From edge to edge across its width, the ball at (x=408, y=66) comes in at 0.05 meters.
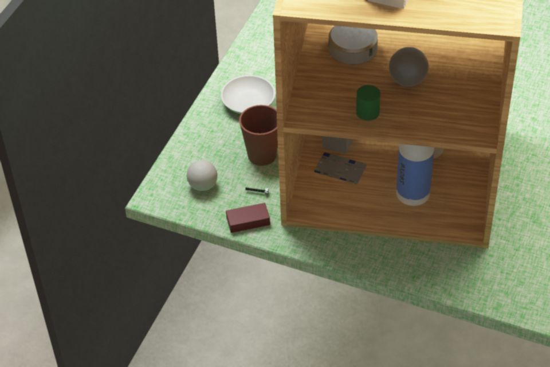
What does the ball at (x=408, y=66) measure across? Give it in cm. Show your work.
Real span = 5.0 cm, as given
Answer: 5.0 cm
